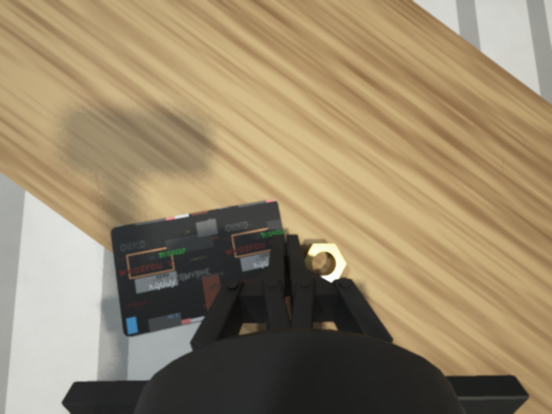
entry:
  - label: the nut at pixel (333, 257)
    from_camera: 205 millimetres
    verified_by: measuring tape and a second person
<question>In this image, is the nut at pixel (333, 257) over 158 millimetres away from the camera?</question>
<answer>yes</answer>
